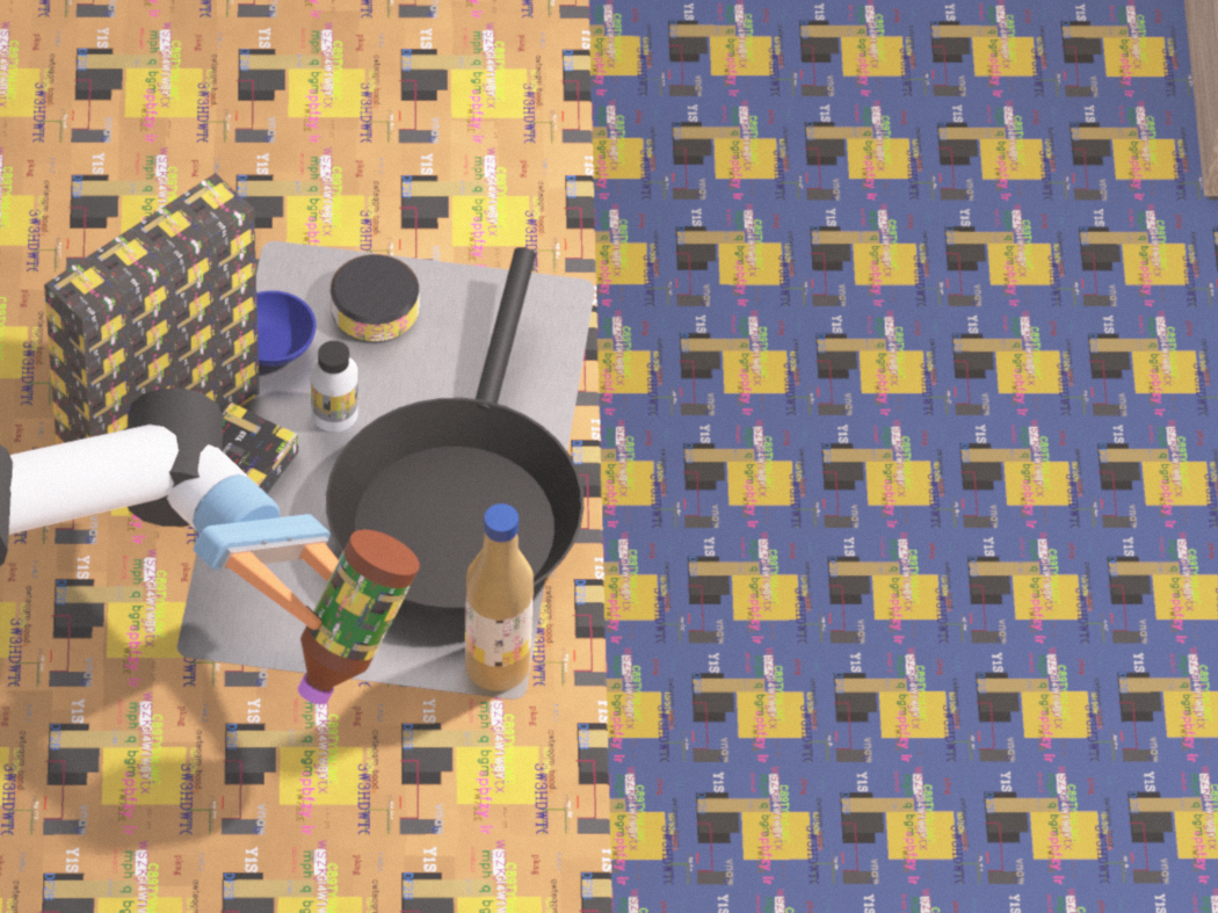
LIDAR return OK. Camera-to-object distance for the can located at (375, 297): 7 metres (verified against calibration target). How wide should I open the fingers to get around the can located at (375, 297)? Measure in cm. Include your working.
Distance from the camera = 700.0 cm (from the question)
Edges: (331, 297), (418, 297)
Span in pixels = 418 - 331 = 87 px
Focal length ≈ 5960 px
True span = distance from the camera × span in pixels / focal length = 700.0 × 87 / 5960 = 10.2 cm
